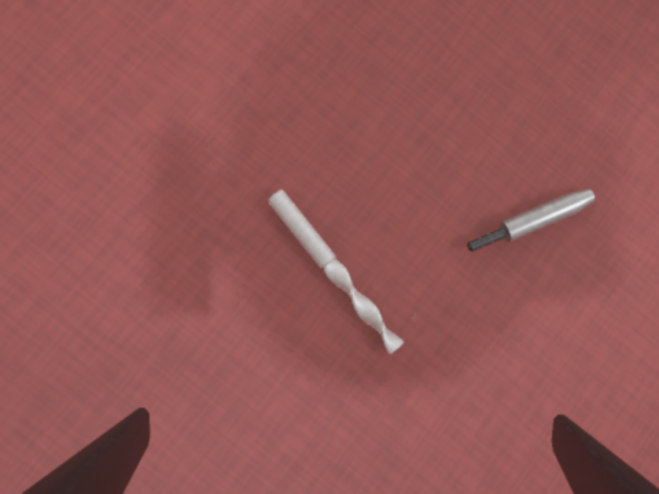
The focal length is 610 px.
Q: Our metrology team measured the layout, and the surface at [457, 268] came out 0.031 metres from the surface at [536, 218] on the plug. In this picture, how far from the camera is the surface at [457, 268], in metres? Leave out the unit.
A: 0.207
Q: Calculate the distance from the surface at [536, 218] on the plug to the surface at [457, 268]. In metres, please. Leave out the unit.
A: 0.031
